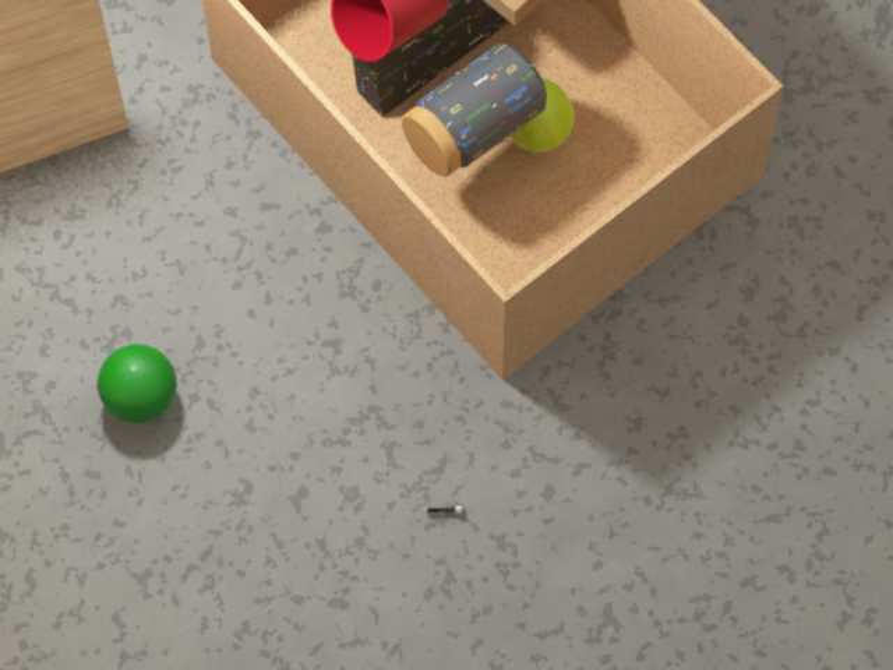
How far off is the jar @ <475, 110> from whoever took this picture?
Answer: Looks like 8.2 feet.
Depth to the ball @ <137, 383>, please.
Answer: It's 8.1 feet away.
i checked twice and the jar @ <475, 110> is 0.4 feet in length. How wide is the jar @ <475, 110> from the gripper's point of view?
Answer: 0.2 feet wide.
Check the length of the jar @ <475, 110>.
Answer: No need to estimate: it's 0.4 feet.
